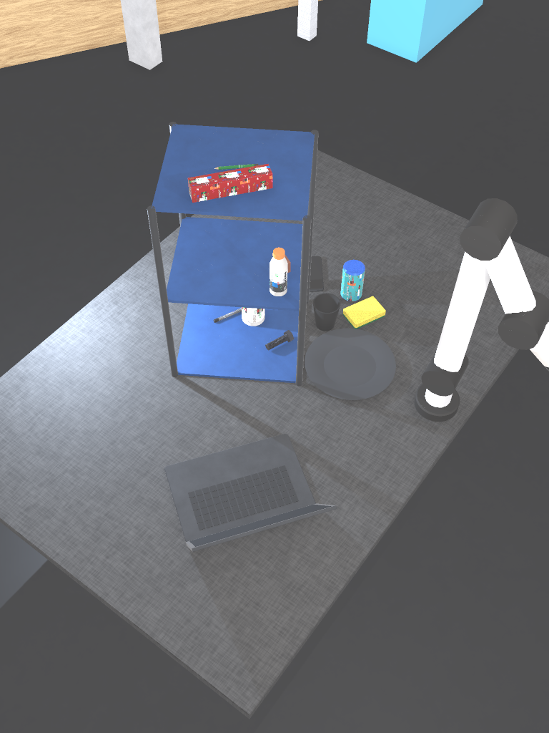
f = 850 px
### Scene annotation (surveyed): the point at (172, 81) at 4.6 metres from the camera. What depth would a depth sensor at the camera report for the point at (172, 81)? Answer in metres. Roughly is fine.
4.6

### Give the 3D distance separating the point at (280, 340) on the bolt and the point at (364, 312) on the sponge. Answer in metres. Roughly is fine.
0.3

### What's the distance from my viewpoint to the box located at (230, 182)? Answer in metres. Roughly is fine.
1.9

